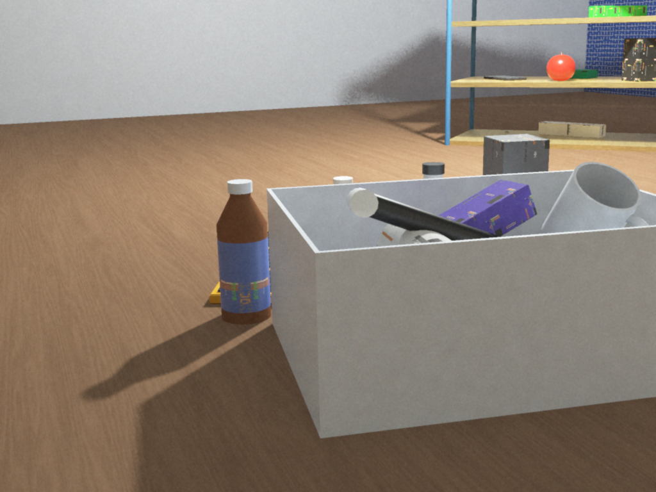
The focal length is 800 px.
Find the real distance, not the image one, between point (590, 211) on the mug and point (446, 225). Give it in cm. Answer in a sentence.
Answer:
As the crow flies, point (590, 211) on the mug to point (446, 225) is 14 centimetres.
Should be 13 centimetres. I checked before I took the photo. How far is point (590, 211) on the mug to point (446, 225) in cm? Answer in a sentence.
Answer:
The vector from point (590, 211) on the mug to point (446, 225) has a length of 13 centimetres.
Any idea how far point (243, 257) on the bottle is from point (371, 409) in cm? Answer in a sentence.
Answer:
Taking depth into account, point (243, 257) on the bottle and point (371, 409) are 30 centimetres apart.
